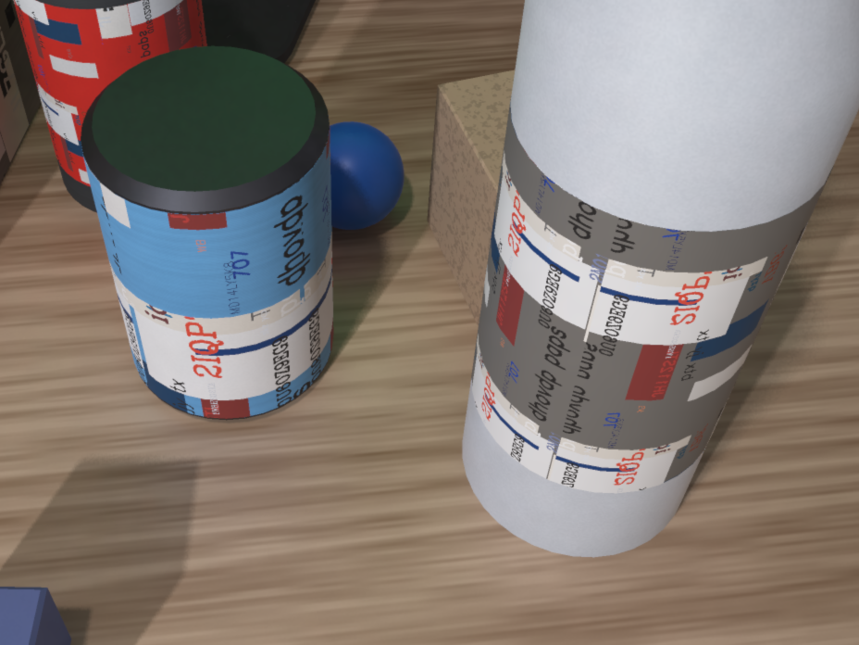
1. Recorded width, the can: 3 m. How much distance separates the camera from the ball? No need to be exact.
About 16 inches.
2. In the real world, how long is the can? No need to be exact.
About 5 inches, I think.
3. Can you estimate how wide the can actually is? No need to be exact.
About 3 inches, going by the photo. Is 3 m a typo?
